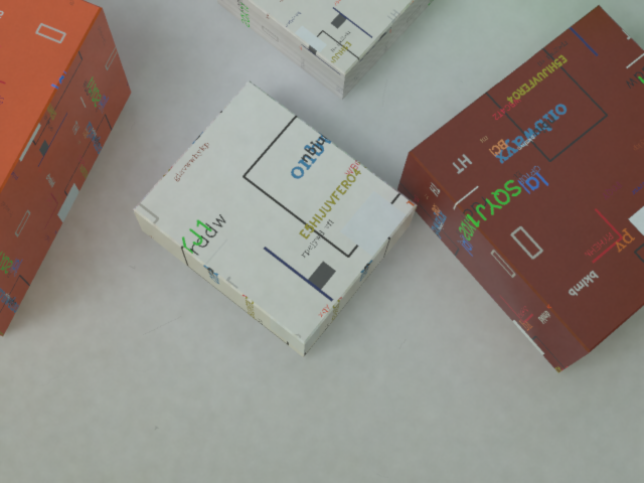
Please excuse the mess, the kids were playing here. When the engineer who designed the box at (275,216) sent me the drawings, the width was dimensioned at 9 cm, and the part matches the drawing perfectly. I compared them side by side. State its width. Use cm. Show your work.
Actual size ~ 9.0 cm (from the question)
No estimate is needed, so the answer is 9.0 cm.
